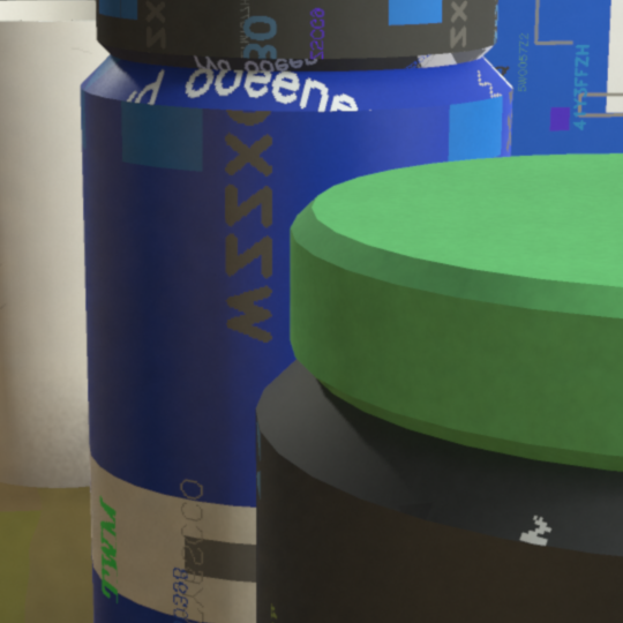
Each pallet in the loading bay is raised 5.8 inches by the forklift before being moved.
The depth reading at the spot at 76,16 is 19.2 inches.
